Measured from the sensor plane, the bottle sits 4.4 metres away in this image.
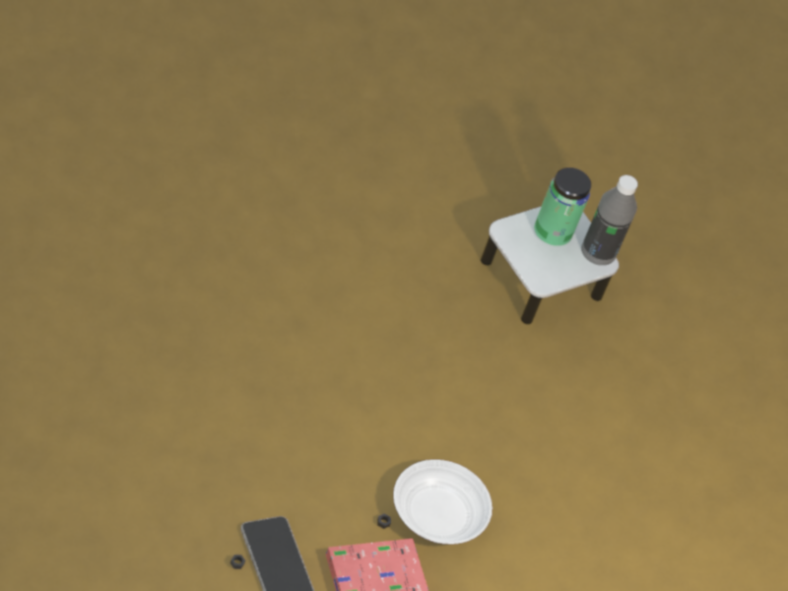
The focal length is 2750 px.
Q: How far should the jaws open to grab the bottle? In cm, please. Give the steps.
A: Distance from the camera ≈ 440.0 cm (given)
Edges: (595, 212), (628, 227)
Span in pixels = √((628 − 595)² + (227 − 212)²) = 36 px
True span = distance from the camera × span in pixels / focal length = 440.0 × 36 / 2750 = 5.8 cm
